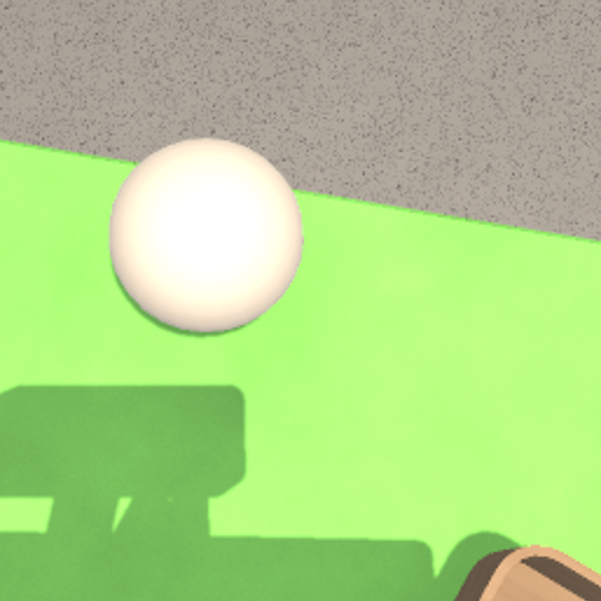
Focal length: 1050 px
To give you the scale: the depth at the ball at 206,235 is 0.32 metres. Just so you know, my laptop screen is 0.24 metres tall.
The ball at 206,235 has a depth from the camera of 0.32 metres.
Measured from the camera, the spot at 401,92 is 1.48 metres away.
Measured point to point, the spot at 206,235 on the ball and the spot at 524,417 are 0.13 metres apart.
